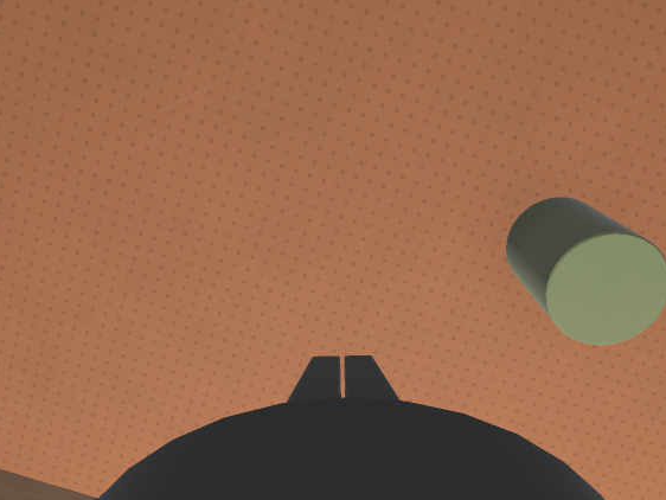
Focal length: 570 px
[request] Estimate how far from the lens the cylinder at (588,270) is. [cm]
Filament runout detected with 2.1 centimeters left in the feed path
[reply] approx. 26.8 centimeters
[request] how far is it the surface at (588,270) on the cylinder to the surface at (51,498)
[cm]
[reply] approx. 134.3 centimeters
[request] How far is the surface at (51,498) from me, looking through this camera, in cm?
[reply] approx. 125.5 centimeters
